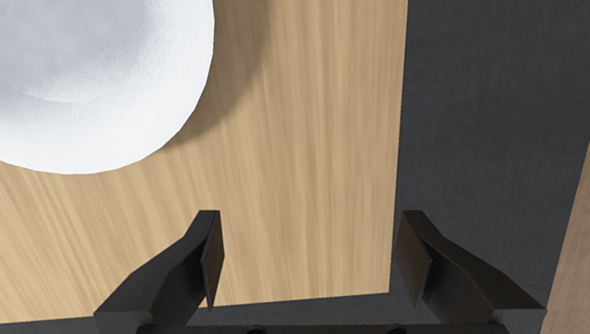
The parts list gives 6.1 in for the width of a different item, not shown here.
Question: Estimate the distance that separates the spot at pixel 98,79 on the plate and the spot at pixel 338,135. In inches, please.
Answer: 5

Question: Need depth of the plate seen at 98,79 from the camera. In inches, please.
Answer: 6.6

